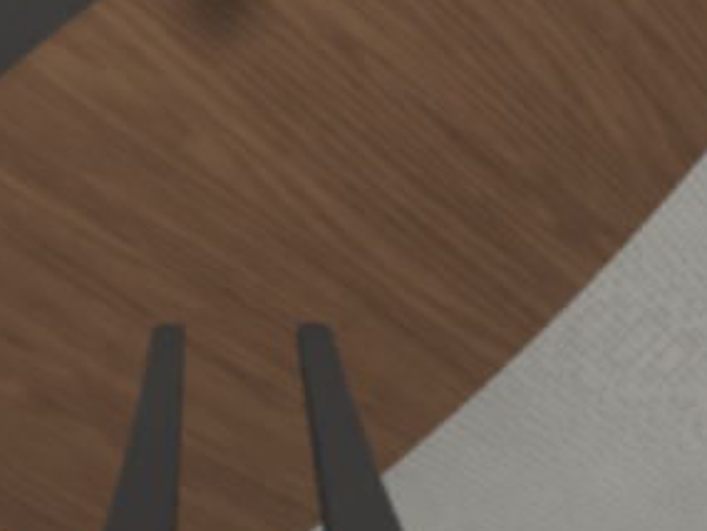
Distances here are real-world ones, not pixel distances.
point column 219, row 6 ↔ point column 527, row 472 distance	67.5 inches
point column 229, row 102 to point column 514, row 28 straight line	7.5 inches
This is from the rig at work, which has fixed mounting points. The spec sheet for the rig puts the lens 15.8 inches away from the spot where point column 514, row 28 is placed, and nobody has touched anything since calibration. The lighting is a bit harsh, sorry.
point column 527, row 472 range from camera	67.4 inches
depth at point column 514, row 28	15.8 inches
